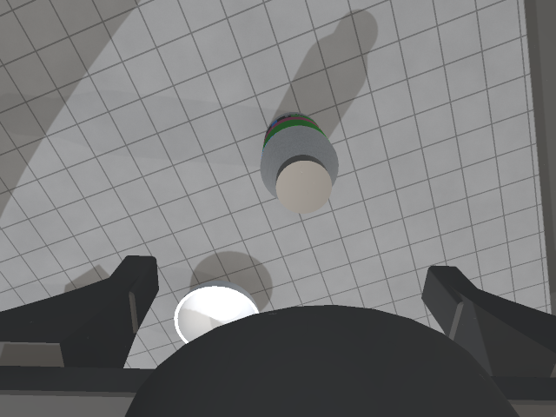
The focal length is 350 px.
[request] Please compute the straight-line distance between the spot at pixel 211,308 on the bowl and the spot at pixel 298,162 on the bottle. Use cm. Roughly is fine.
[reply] 24 cm
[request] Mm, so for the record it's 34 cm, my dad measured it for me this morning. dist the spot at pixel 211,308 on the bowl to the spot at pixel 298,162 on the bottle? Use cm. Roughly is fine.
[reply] 34 cm
